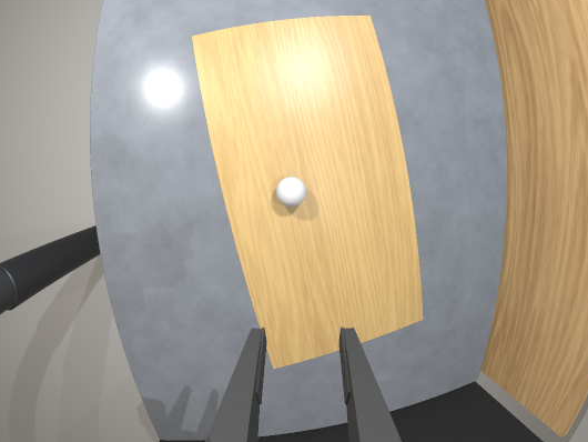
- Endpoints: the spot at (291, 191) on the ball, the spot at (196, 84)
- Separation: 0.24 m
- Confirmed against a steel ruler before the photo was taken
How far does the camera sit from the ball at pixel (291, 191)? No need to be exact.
It's 0.44 m away.

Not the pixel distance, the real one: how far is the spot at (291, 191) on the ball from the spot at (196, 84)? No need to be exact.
Straight line: 0.24 m.

